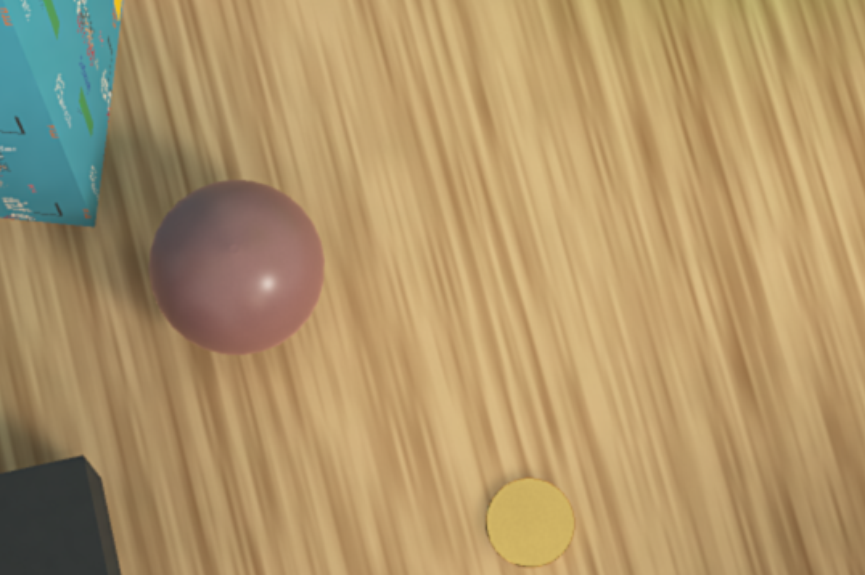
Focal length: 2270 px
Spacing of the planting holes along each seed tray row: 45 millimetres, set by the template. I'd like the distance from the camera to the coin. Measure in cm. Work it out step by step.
Real span ≈ 2.0 cm
Edge pixels: (486, 522), (574, 522)
Apparent span = 574 - 486 = 88 px
Depth = focal length · real span / apparent span = 2270 · 2.0 / 88 = 51.6 cm
